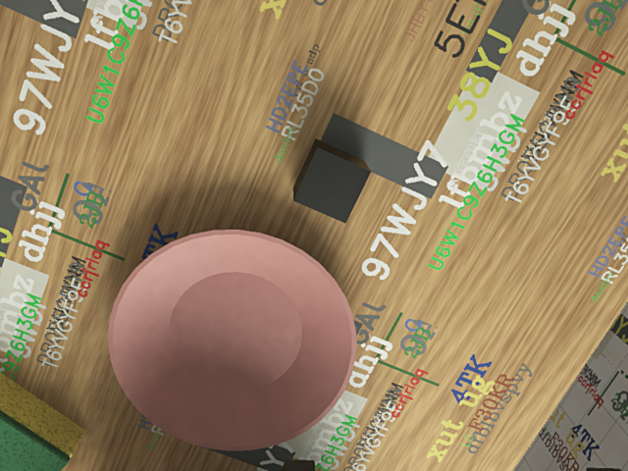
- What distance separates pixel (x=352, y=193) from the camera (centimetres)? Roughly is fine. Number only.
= 32
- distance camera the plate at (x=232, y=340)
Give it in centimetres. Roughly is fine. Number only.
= 38
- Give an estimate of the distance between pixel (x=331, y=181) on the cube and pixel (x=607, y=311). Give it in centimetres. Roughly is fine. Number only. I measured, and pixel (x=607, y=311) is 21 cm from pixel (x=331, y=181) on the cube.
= 21
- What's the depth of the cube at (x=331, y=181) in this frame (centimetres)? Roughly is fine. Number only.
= 32
